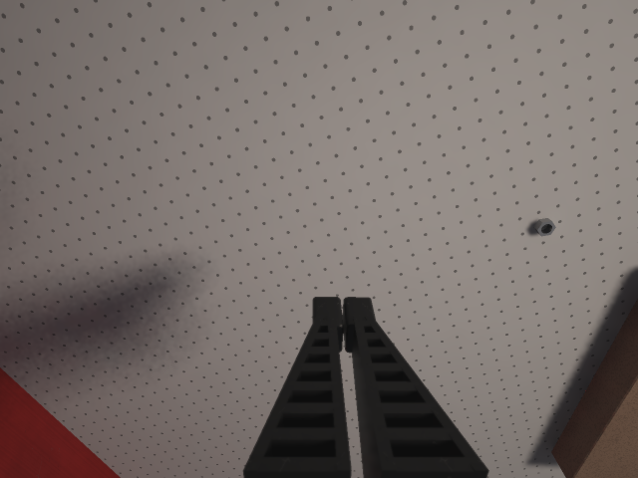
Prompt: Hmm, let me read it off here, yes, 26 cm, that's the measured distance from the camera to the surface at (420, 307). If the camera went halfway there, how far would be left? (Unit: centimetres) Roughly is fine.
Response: 13 cm

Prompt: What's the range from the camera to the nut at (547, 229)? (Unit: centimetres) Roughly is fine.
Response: 23 cm

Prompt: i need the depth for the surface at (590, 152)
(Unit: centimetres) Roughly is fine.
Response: 21 cm

